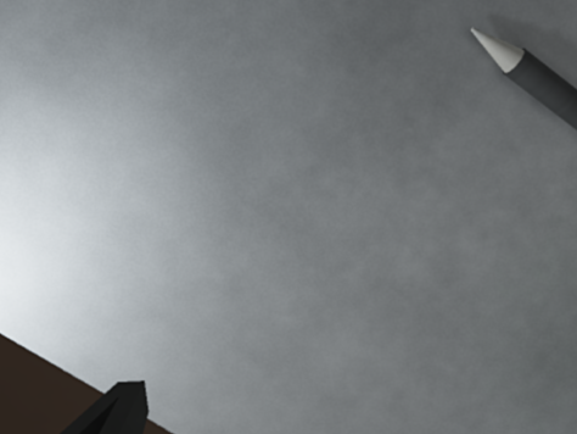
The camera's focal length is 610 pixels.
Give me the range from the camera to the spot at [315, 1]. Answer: Roughly 183 mm
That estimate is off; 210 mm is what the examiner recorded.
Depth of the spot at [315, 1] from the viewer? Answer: 210 mm
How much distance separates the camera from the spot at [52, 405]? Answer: Roughly 1468 mm
